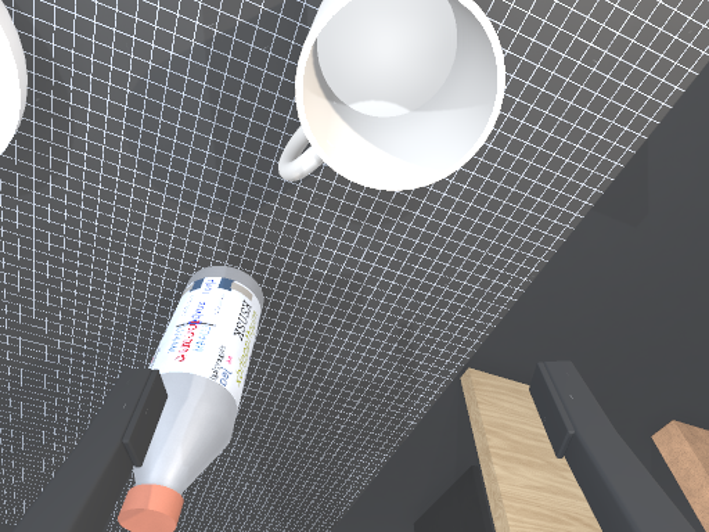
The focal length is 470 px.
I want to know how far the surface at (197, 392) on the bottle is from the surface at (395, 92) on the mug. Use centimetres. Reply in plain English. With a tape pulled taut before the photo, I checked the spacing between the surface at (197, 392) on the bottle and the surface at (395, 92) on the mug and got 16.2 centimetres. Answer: It comes to 16.2 centimetres.
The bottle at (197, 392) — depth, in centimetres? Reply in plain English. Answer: 20.6 centimetres from the camera.
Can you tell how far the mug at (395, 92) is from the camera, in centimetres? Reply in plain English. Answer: The depth is 21.6 centimetres.
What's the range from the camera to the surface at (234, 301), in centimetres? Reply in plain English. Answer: That's 25.9 centimetres.
